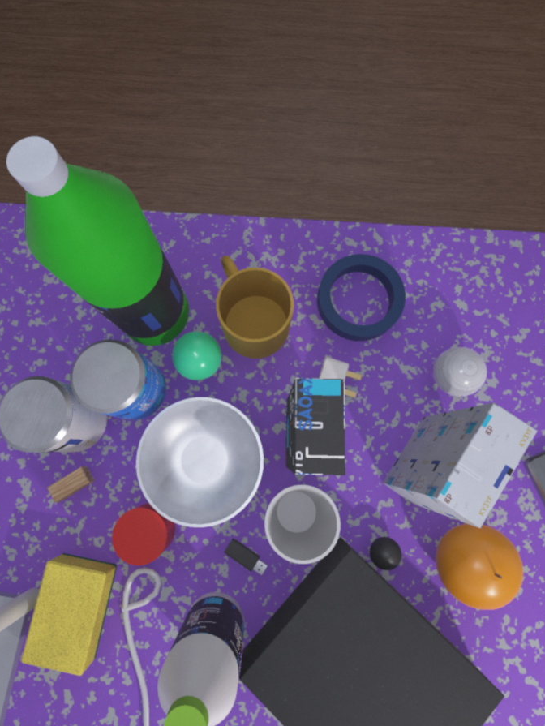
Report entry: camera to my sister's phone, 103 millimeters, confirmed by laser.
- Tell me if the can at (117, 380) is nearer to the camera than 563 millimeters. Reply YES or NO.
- YES.
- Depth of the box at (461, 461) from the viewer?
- Approximately 381 millimeters.
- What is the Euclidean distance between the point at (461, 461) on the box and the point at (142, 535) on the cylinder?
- Approximately 324 millimeters.
